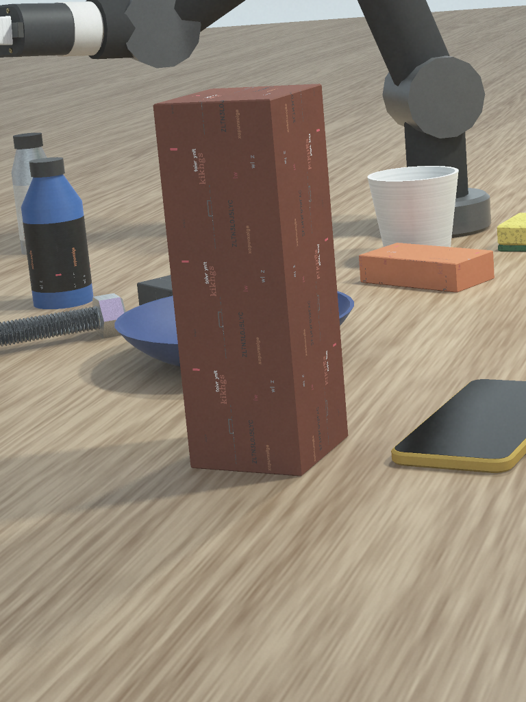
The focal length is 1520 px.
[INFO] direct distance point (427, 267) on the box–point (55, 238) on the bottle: 323 mm.
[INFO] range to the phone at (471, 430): 892 mm.
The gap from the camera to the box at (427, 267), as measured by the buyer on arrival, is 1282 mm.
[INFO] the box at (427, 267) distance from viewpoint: 1282 mm.
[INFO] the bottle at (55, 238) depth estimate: 1323 mm.
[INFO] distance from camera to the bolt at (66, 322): 1209 mm.
